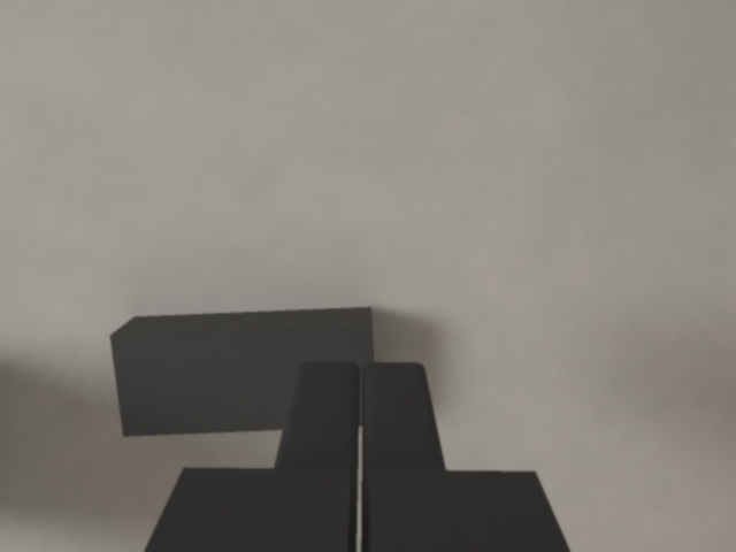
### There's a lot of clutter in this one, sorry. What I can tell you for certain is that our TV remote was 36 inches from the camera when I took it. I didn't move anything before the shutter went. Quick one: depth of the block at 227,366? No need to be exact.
8 inches

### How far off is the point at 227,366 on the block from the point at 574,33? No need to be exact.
6 inches

